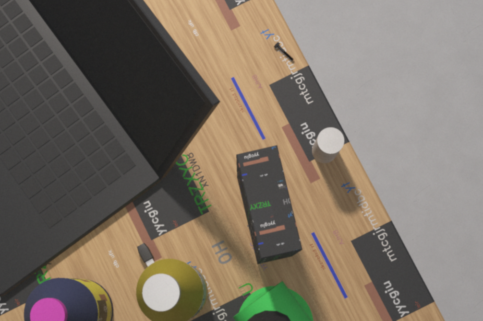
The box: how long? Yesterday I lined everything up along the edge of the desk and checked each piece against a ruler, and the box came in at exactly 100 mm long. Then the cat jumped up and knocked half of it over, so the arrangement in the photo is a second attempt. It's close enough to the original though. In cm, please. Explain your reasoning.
Actual size ≈ 10.0 cm, as given
Answer: 10.0 cm
